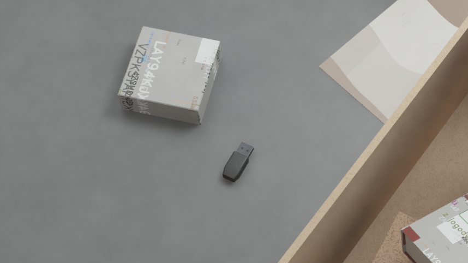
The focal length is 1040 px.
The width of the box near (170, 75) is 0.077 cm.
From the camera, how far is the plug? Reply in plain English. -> Somewhere near 0.92m.
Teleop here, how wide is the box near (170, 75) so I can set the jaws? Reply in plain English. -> Roughly 0.077m. The 0.077 cm figure must have the wrong number or unit.
